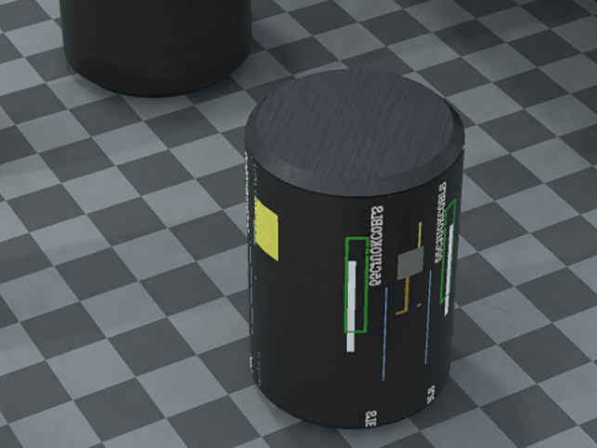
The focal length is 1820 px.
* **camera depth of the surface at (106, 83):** 32.2 inches
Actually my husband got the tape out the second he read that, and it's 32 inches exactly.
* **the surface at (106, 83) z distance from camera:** 32 inches
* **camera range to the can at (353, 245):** 23.3 inches
